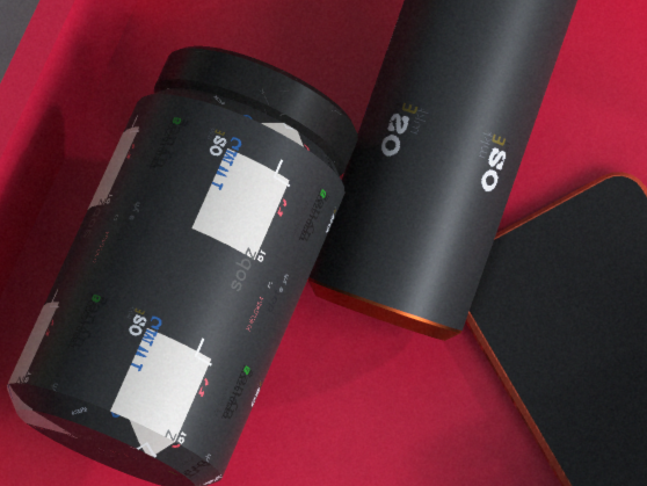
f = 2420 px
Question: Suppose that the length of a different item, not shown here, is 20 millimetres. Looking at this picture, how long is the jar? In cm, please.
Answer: Around 13.4cm

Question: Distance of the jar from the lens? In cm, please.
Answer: Around 72.1cm

